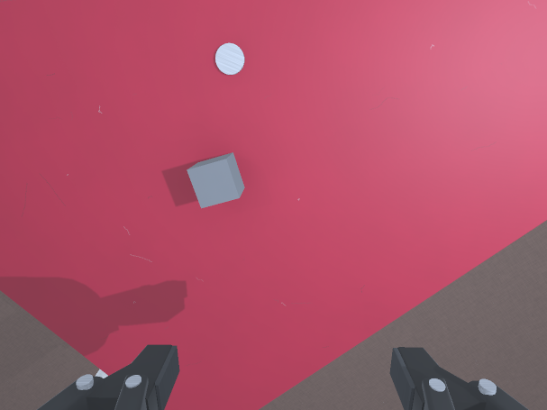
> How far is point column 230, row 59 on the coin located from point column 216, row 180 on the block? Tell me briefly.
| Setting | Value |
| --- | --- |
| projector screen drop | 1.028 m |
Somewhere around 0.078 m.
